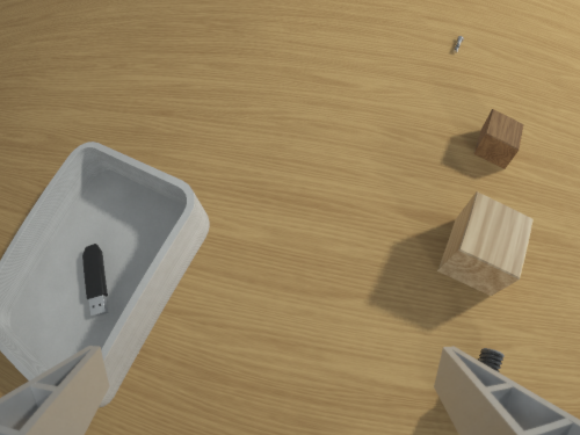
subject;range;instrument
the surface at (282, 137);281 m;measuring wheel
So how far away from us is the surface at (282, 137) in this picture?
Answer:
It looks closer to 281 millimeters, so I'd double-check that 281 m.
